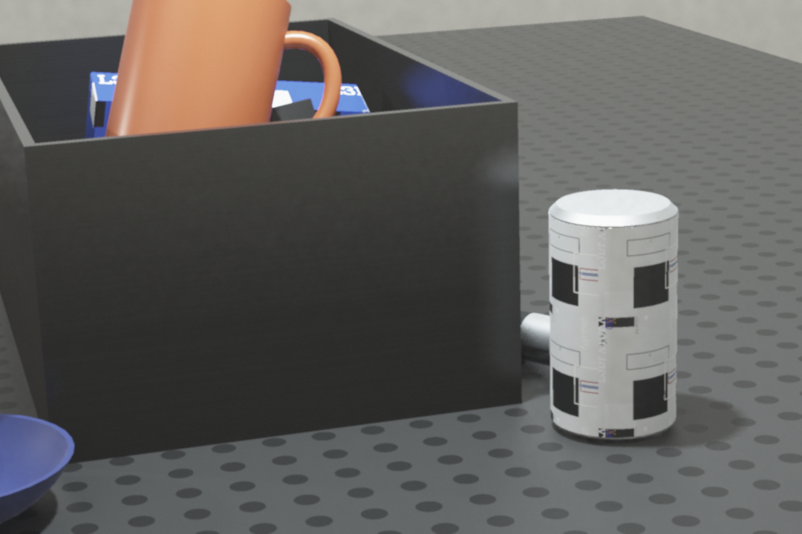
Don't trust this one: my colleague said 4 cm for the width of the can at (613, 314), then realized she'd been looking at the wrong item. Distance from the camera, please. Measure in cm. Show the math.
Actual size ≈ 6.5 cm
Opposite edges: (549, 316), (676, 316)
Apparent size = 676 - 549 = 127 px
Focal length ≈ 1760 px
Distance = focal length * actual size / apparent size = 1760 * 6.5 / 127 = 90.1 cm
